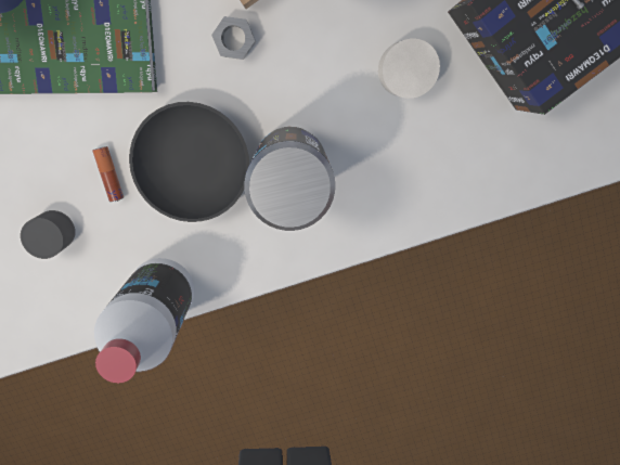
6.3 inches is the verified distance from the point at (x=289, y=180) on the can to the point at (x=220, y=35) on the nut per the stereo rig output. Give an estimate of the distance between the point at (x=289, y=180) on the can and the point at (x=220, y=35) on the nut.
I'll go with the given 6.3 inches.
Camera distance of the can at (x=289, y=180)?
15.3 inches.
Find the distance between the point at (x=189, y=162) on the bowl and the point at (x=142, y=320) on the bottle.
Straight line: 6.2 inches.
